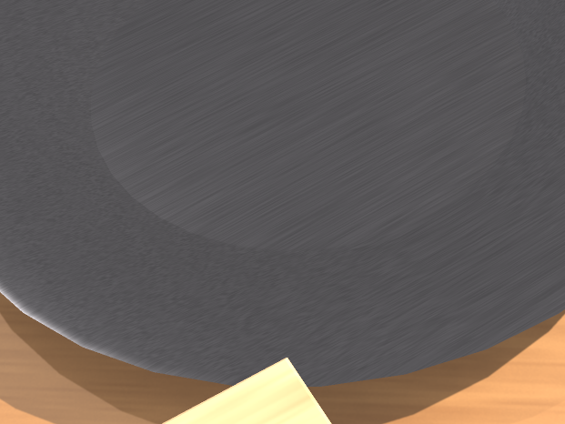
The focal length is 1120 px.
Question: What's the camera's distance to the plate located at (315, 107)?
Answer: approx. 38.2 cm

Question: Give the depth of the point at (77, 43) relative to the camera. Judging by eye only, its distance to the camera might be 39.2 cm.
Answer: approx. 41 cm

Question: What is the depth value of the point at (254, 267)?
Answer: approx. 33.9 cm

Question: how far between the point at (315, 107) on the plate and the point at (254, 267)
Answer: approx. 7 cm

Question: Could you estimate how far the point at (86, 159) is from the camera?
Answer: approx. 37.5 cm

